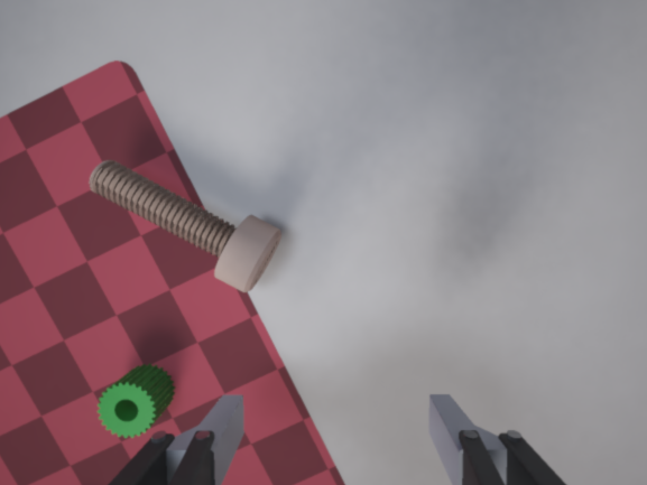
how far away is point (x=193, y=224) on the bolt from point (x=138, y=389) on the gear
approx. 9.5 cm
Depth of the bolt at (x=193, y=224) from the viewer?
approx. 17.1 cm
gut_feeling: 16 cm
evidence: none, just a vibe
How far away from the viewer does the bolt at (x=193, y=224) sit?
approx. 17.1 cm
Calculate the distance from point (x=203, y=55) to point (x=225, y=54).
approx. 1.3 cm
